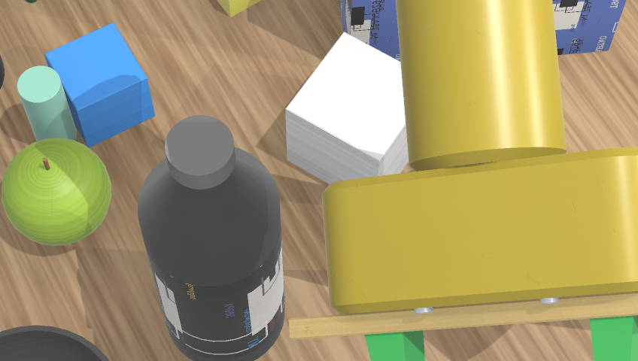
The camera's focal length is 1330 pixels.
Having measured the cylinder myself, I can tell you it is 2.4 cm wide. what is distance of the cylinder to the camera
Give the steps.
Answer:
True size ≈ 2.4 cm, as given
Endpoints: (26, 112), (66, 99)
Apparent size = √((66 - 26)² + (112 - 99)²) = 42 px
Distance from the camera = focal length · true size / apparent size = 1330 · 2.4 / 42 = 76.0 cm
